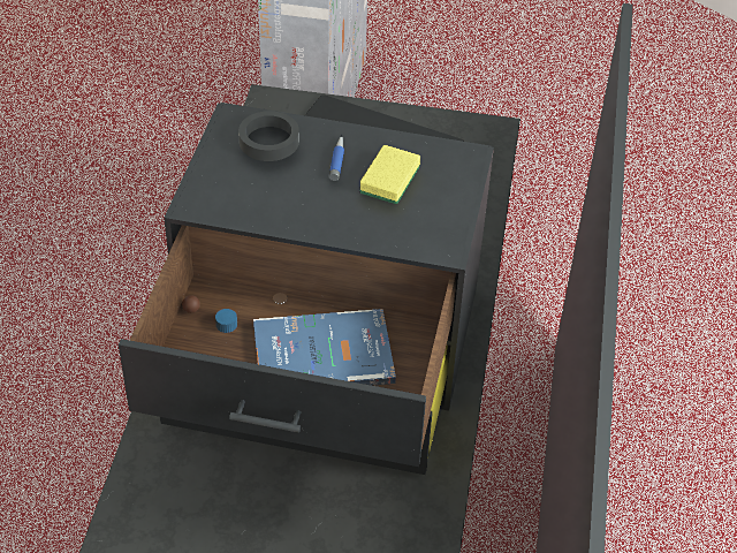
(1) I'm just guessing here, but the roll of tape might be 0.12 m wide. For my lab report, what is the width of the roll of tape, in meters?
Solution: Approx. 0.1 m
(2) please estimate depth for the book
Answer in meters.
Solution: Approx. 2.13 m
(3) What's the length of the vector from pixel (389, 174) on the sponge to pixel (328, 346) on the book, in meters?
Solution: Approx. 0.29 m
